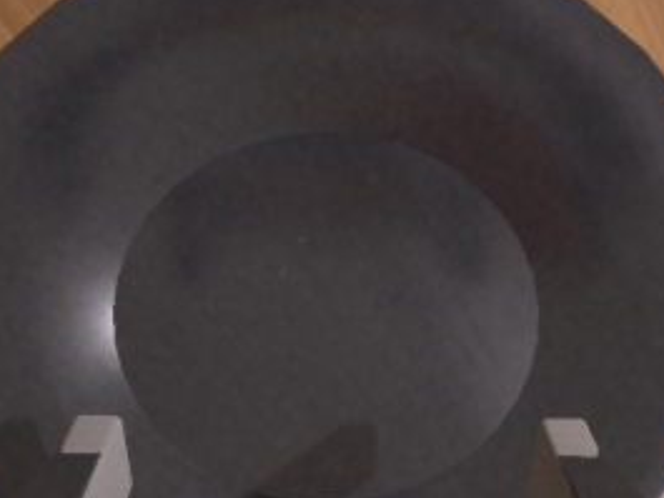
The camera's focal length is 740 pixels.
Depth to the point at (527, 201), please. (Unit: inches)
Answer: 5.7in
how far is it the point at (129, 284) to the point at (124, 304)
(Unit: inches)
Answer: 0.2in
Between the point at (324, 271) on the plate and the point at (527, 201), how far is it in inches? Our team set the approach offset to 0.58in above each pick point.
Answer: 1.7in
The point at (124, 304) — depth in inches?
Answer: 6.2in
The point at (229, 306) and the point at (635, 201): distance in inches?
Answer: 3.3in
